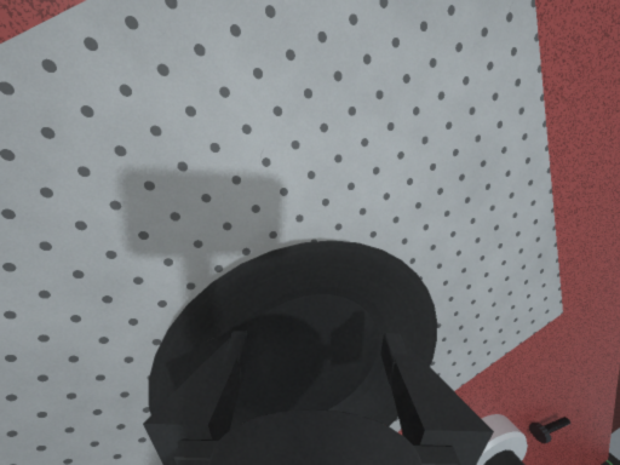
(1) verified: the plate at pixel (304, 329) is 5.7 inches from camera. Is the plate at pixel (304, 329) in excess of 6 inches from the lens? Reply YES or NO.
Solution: NO.
